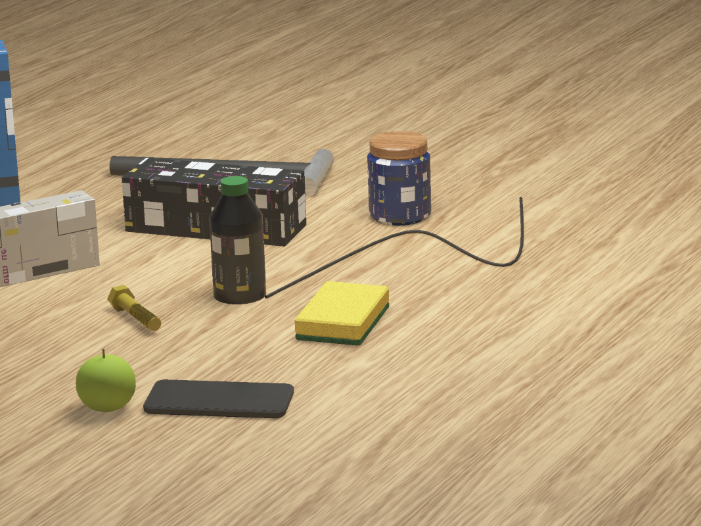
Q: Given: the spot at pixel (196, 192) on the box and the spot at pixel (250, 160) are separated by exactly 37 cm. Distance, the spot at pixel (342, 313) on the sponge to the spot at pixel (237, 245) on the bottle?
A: 19 cm.
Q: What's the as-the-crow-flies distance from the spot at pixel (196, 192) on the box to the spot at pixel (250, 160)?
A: 37 cm.
